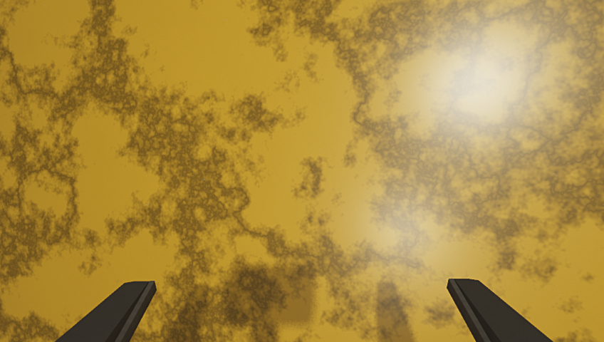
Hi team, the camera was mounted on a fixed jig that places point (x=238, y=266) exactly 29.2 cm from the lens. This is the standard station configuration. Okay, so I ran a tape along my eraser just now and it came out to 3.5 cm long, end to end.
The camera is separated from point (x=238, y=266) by 29.2 cm.
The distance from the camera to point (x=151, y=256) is 31.5 cm.
